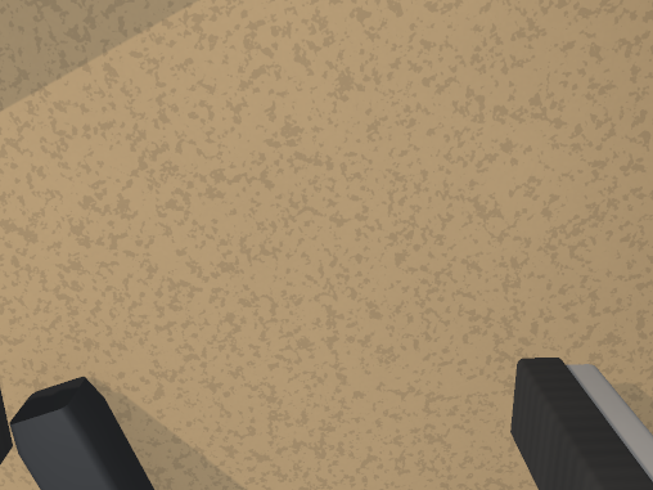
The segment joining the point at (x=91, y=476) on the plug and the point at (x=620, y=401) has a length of 0.09 m.
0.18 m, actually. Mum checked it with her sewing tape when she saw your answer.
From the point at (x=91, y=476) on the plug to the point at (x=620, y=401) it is 0.18 m.
